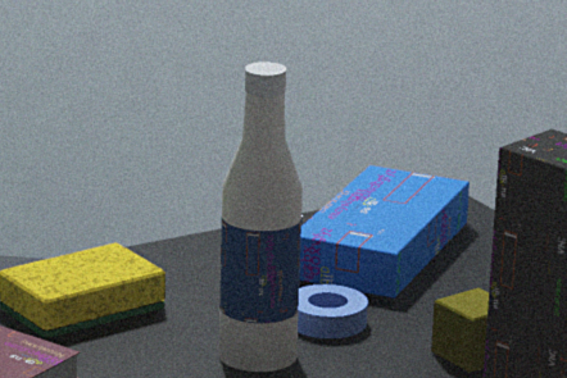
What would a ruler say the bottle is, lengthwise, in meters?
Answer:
0.24 m
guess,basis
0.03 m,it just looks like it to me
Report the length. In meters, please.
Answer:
0.24 m
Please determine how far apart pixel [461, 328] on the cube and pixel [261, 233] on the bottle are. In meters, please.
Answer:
0.17 m
